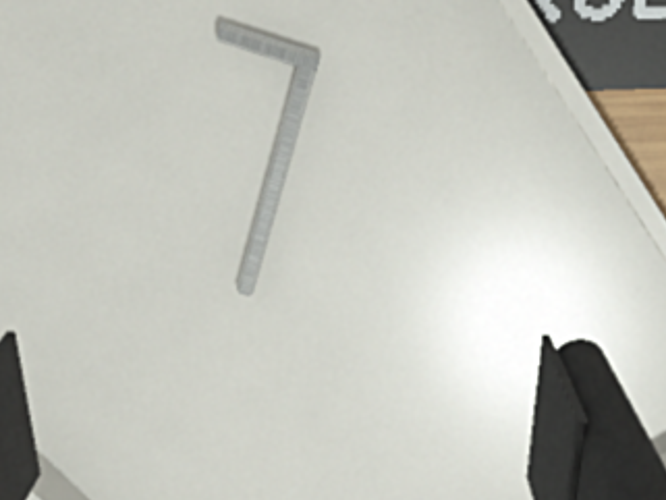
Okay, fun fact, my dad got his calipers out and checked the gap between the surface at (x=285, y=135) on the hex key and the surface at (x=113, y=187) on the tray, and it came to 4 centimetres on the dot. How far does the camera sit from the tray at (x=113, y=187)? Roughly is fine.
It's 20 centimetres away.

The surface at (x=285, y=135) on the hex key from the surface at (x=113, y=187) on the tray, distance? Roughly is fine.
I get 4 centimetres.

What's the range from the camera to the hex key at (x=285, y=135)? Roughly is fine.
Depth: 19 centimetres.

